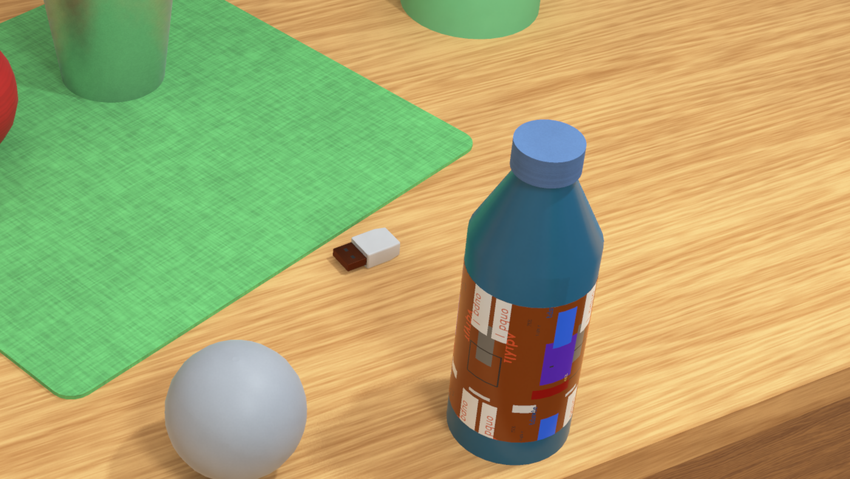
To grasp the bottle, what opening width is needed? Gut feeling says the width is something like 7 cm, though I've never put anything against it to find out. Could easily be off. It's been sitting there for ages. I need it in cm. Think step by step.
Depth: about 67.3 cm
Edges: (461, 284), (593, 300)
Apparent span = sqrt((593 - 461)^2 + (300 - 284)^2) = 133 px
Focal length: about 1570 px
Physical span = depth * apparent span / focal length = 67.3 * 133 / 1570 = 5.7 cm
